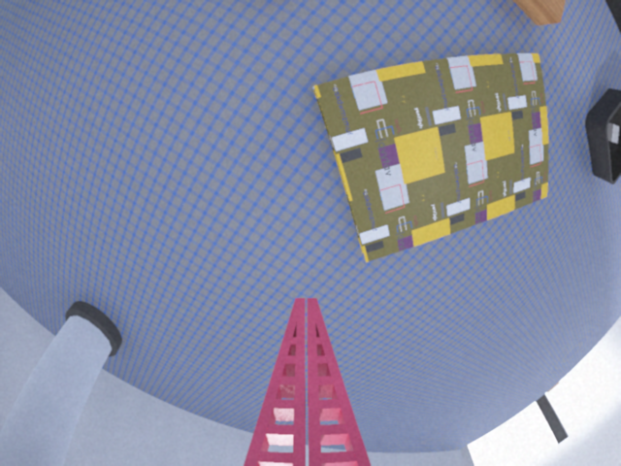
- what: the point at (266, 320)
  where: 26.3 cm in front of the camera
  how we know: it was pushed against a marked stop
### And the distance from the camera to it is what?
Relative to the camera, the point at (266, 320) sits at a depth of 26.3 cm.

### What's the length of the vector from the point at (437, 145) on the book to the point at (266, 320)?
As the crow flies, the point at (437, 145) on the book to the point at (266, 320) is 22.6 cm.

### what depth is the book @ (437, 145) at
The distance from the camera to the book @ (437, 145) is 17.4 cm.

